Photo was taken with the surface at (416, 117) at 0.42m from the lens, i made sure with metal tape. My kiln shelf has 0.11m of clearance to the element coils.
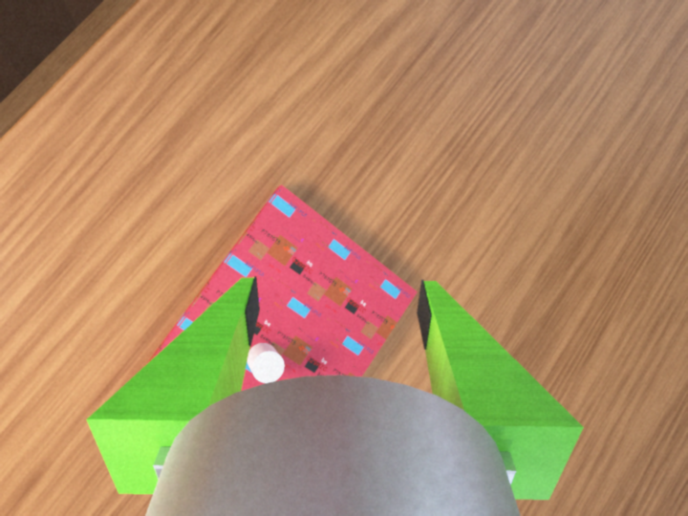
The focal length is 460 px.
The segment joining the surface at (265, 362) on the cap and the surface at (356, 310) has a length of 0.093m.
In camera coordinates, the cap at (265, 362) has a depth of 0.339m.
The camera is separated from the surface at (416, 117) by 0.42m.
